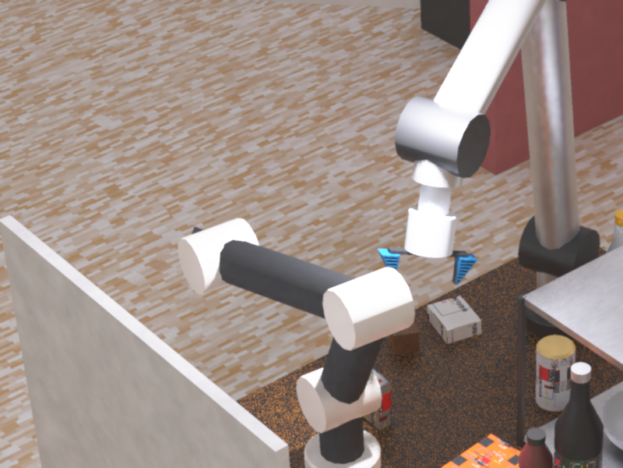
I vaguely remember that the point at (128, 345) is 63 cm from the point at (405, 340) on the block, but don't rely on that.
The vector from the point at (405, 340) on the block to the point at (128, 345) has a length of 88 cm.
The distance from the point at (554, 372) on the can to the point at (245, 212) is 207 cm.
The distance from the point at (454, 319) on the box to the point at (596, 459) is 57 cm.
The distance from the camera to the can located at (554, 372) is 325 cm.
